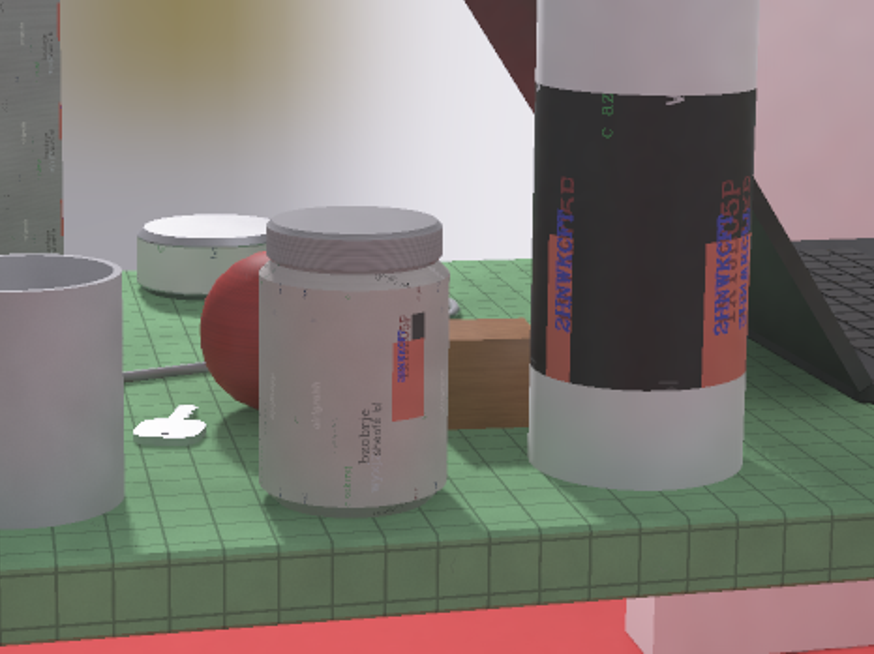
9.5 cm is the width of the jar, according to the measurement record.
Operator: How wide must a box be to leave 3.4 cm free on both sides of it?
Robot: 16.3 cm
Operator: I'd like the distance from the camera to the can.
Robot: 154.2 cm
